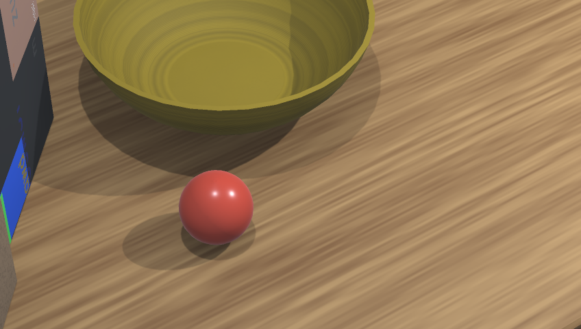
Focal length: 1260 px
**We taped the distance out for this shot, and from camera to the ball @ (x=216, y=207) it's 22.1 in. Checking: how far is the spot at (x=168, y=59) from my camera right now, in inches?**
26.6 in.

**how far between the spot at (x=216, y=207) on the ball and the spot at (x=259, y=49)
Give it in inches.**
5.8 in.

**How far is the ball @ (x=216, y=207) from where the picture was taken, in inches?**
22.1 in.

